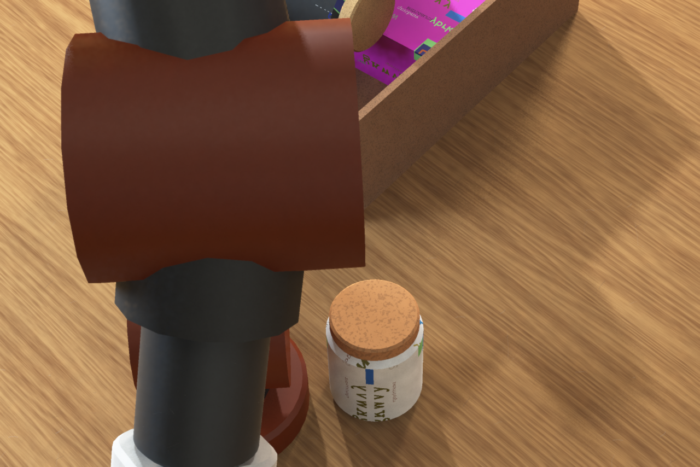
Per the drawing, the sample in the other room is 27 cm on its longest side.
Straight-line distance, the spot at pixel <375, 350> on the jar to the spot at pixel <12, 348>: 34 cm.
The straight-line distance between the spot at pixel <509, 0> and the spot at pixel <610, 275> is 29 cm.
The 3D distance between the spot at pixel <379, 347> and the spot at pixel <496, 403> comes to 14 cm.
